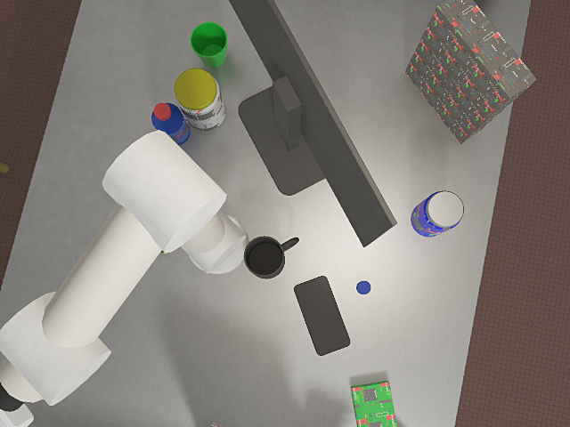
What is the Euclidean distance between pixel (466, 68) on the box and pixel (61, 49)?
1561 millimeters.
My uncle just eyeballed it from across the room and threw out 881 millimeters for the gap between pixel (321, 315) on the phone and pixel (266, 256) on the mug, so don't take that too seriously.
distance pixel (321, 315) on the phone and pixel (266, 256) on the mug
158 millimeters.
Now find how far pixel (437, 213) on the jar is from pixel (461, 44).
290 millimeters.
